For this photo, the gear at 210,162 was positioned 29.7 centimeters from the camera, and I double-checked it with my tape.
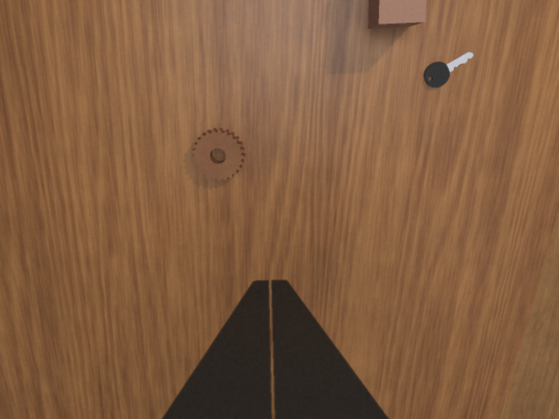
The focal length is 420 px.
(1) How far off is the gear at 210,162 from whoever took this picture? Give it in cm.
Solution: 29.7
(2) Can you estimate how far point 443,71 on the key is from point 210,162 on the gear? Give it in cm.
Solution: 17
